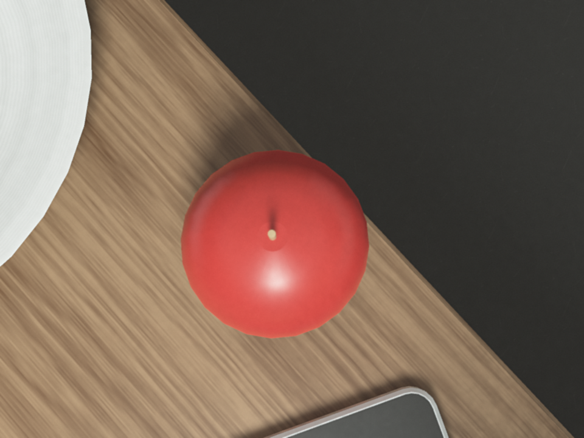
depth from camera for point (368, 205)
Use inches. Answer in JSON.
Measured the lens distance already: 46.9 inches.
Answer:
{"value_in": 46.9}
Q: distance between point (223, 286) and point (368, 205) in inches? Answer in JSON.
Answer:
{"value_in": 37.8}
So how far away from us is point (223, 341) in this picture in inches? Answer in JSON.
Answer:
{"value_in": 11.7}
